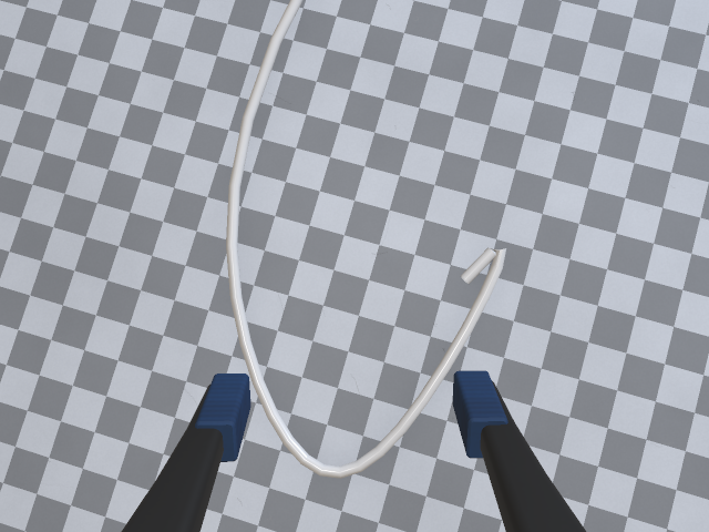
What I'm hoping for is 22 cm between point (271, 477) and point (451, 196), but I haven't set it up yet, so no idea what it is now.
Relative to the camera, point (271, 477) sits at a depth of 25.3 cm.
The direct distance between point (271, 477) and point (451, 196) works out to 12.4 cm.
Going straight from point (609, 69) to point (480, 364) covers 12.3 cm.
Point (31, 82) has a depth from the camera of 28 cm.
